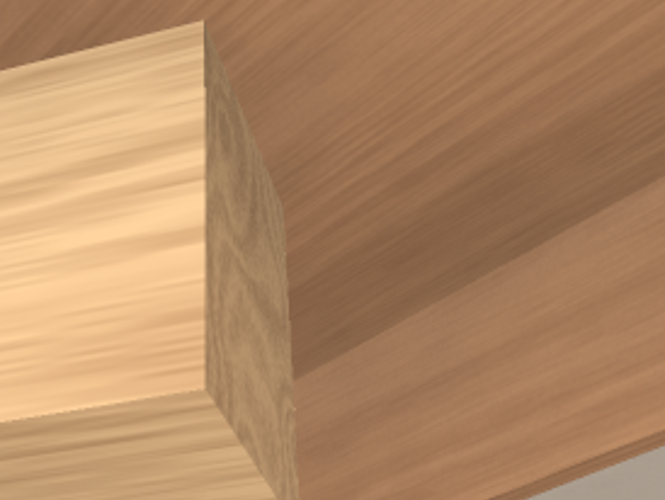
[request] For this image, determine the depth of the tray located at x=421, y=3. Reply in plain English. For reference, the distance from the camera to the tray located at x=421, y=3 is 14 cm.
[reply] The tray located at x=421, y=3 sits 14 cm from the camera.
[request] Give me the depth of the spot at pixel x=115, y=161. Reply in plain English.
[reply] The z-distance from the camera to the spot at pixel x=115, y=161 is 12.8 cm.
